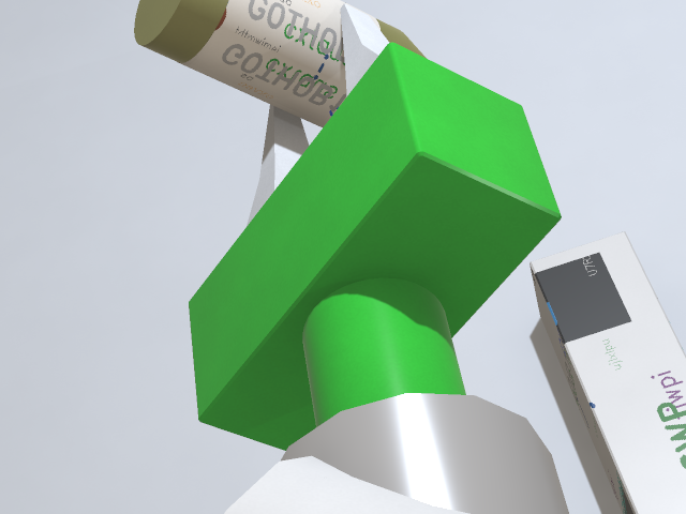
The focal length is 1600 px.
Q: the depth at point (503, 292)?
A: 73.9 centimetres
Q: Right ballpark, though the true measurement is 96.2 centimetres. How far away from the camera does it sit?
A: 96.2 centimetres
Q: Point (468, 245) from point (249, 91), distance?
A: 17.3 centimetres
